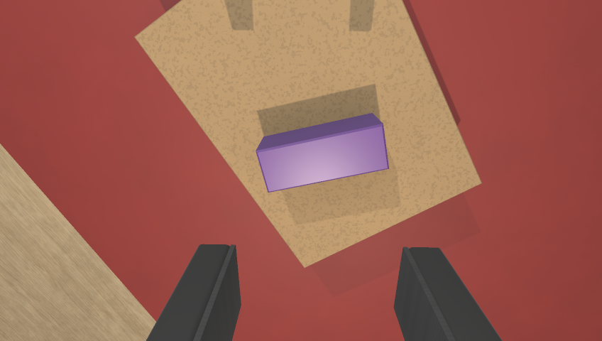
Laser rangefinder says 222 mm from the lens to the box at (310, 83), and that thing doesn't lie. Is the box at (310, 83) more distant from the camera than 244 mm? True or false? false
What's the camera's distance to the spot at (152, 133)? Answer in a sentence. That's 325 mm.
